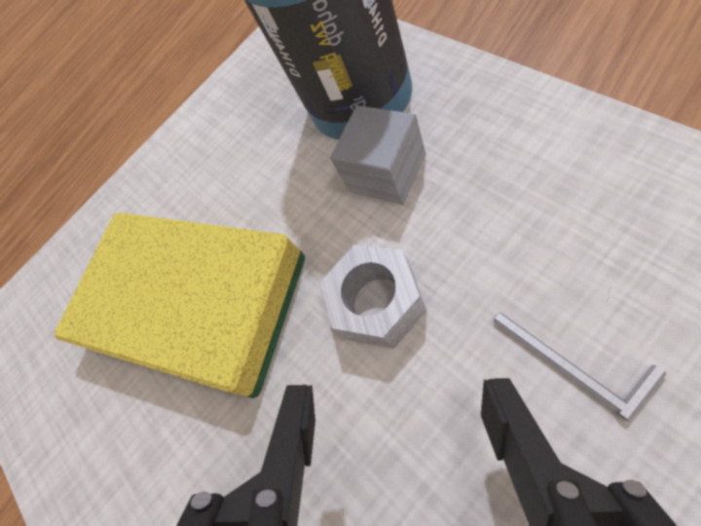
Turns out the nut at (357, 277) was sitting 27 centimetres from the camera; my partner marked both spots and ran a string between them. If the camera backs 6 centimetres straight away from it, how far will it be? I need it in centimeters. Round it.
Going by the figure you gave, it's 33 centimetres.
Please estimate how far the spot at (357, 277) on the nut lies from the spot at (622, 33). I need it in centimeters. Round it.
It comes to 24 centimetres.
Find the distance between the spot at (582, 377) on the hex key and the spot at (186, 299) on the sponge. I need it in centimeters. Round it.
It comes to 23 centimetres.
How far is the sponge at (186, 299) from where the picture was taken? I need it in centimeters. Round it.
Depth: 28 centimetres.
